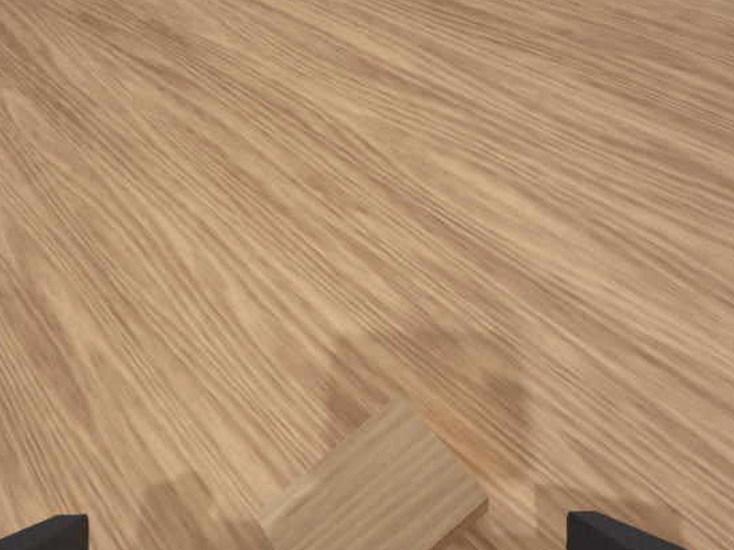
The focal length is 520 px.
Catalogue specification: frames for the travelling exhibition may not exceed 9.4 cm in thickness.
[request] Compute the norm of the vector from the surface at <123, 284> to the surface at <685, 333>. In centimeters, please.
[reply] approx. 22.1 cm
